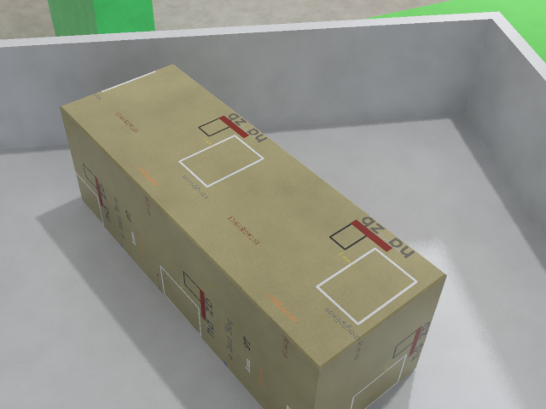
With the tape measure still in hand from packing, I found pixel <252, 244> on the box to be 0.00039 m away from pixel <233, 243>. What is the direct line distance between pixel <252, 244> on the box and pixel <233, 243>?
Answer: I think there's been a mix-up: it looks like 0.008 m, not 0.00039 m.
